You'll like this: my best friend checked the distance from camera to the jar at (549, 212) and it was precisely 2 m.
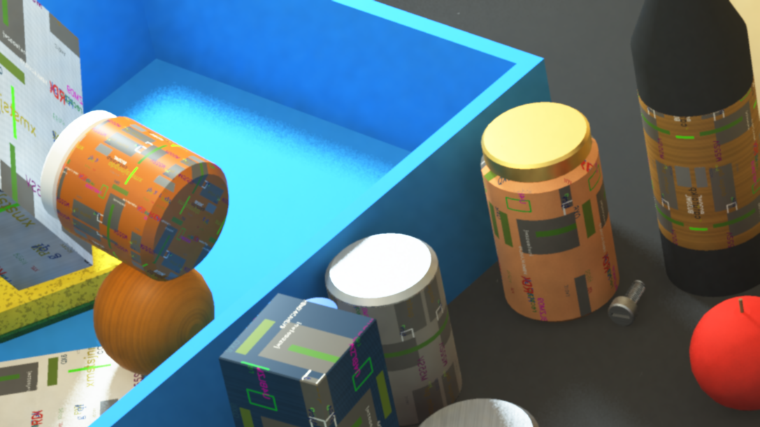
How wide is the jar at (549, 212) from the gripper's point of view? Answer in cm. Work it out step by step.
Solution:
Depth = 200.0 cm (your figure)
Endpoints: (492, 223), (606, 201)
Span in the image = √((606 - 492)² + (223 - 201)²) = 116 px
Focal length ≈ 3930 px
Actual span = depth × span in the image / focal length = 200.0 × 116 / 3930 = 5.9 cm
